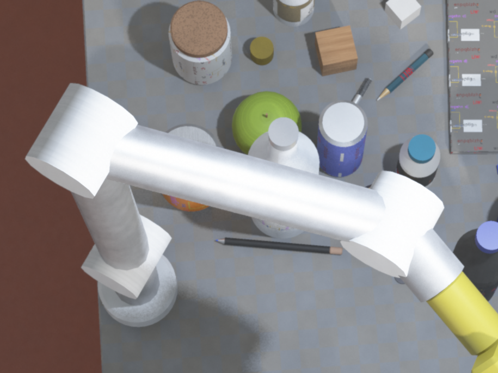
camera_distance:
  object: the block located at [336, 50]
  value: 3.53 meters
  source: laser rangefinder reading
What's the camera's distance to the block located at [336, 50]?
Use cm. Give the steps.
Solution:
Depth = 353.0 cm (your figure)
No estimate is needed, so the answer is 353.0 cm.
